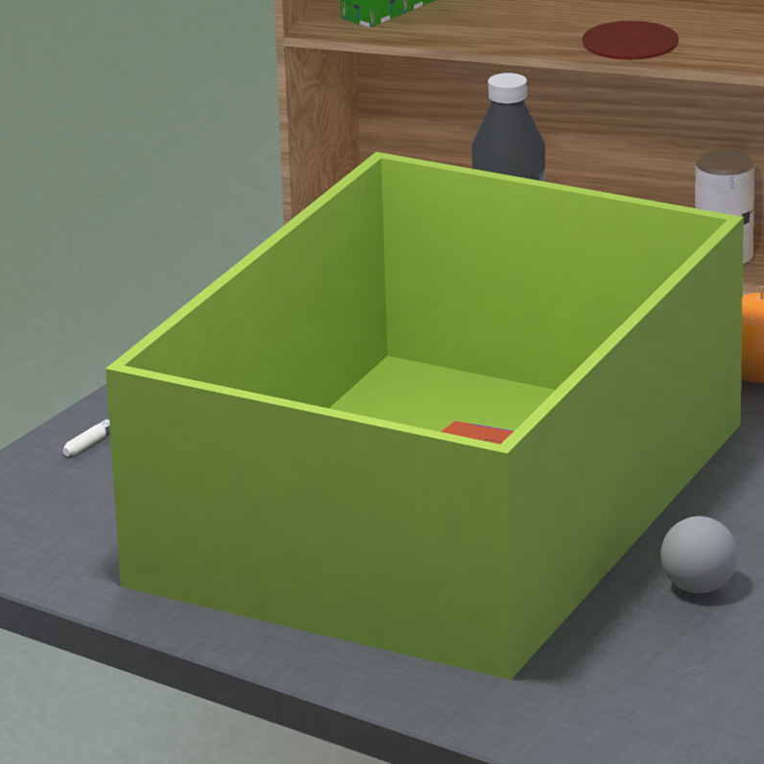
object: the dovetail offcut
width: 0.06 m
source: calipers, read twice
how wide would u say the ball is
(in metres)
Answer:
I'd say 0.05 m.
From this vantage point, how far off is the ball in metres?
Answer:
Its depth is about 2.57 m.
